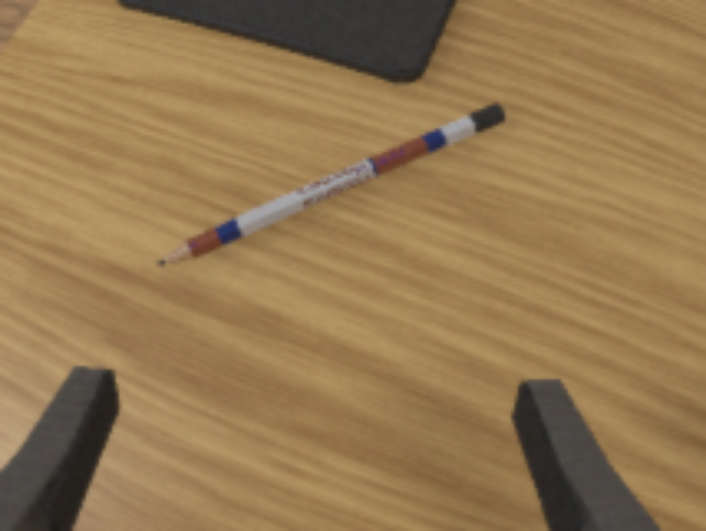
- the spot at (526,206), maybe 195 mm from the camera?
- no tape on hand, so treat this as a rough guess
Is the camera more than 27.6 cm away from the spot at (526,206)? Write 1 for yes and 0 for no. 0
